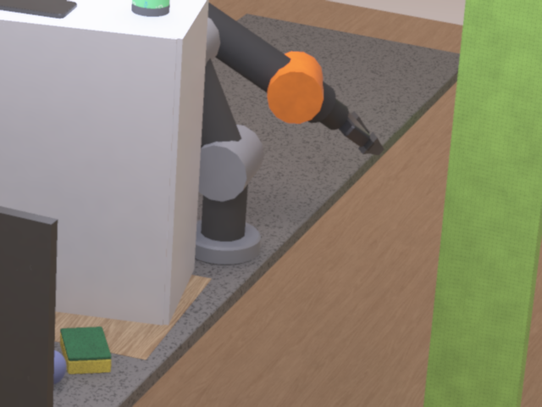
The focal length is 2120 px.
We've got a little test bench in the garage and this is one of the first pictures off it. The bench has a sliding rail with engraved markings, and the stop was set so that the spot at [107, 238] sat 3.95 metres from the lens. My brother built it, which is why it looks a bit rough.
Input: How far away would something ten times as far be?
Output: 39.5 metres
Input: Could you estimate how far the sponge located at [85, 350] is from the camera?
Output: 3.82 metres
